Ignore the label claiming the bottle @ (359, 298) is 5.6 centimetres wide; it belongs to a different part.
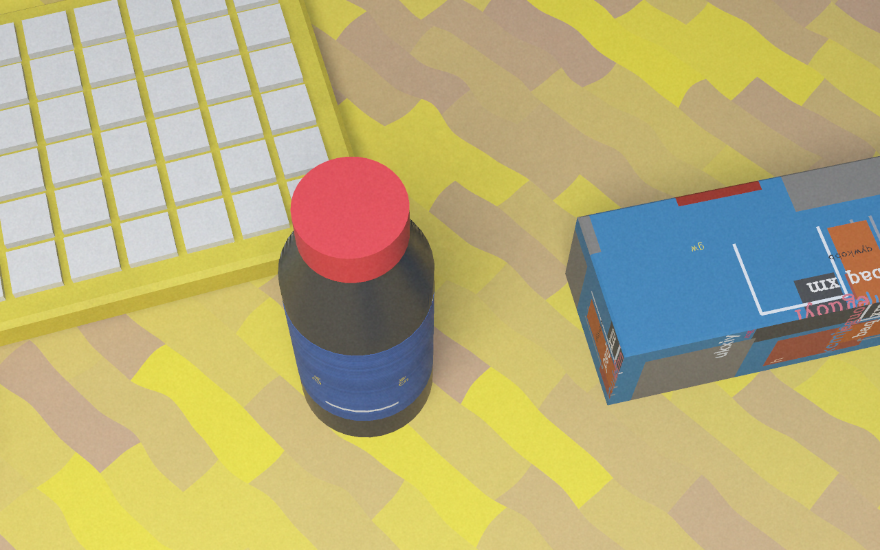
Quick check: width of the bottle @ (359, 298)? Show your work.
Distance ~ 34.1 cm
Endpoints: (282, 297), (434, 297)
Size in pixels = 434 - 282 = 152 px
Focal length ~ 1250 px
Physical size = distance * size in pixels / focal length = 34.1 * 152 / 1250 = 4.1 cm
